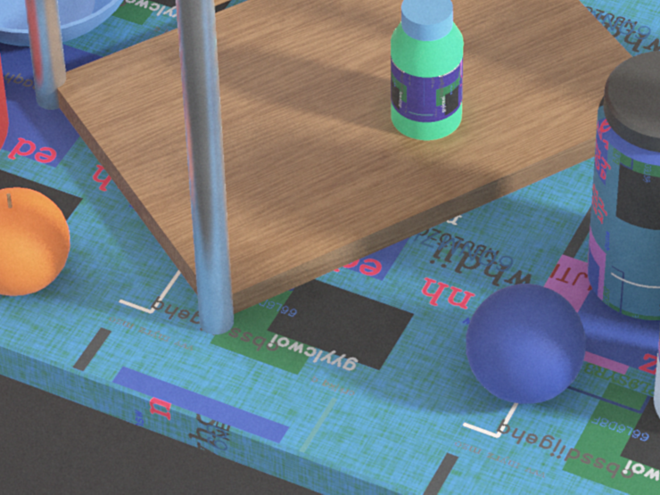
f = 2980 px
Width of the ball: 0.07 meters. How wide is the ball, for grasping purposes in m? 0.07 meters
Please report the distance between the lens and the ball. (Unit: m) 1.73 meters
